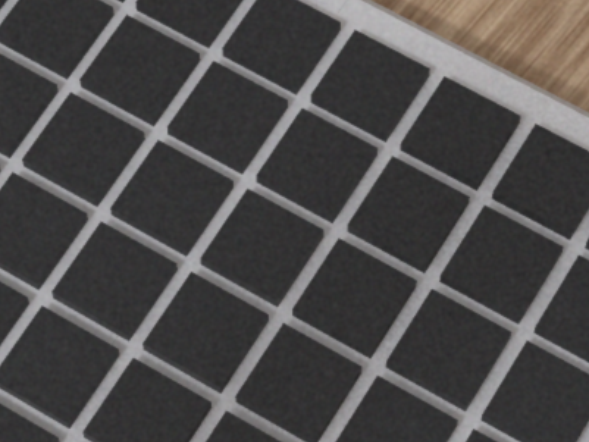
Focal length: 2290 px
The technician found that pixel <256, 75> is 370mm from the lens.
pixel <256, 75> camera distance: 370mm
